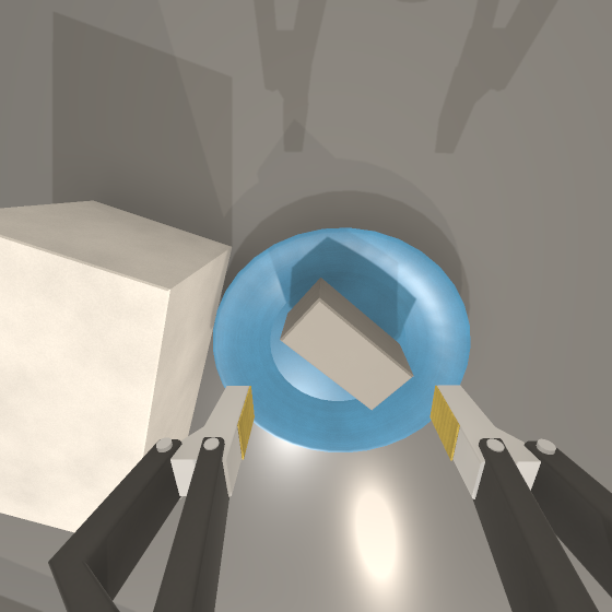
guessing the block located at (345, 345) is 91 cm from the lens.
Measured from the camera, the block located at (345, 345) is 18 cm away.
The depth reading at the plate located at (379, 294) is 22 cm.
